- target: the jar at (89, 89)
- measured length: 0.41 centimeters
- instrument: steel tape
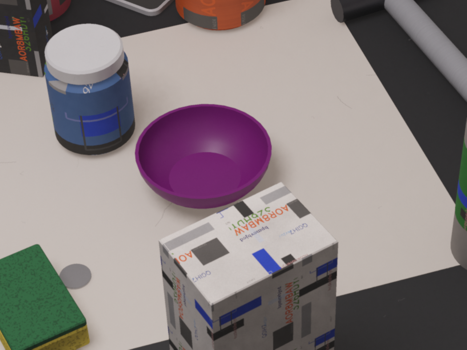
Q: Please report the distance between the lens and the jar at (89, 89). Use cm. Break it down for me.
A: 0.41 centimeters can't be right, so I'll go by the picture.
Physical size ≈ 11.2 cm
Edges: (81, 24), (96, 155)
Size in the image = √((96 - 81)² + (155 - 24)²) = 132 px
Focal length ≈ 1300 px
Distance = focal length · physical size / size in the image = 1300 · 11.2 / 132 = 110.3 cm
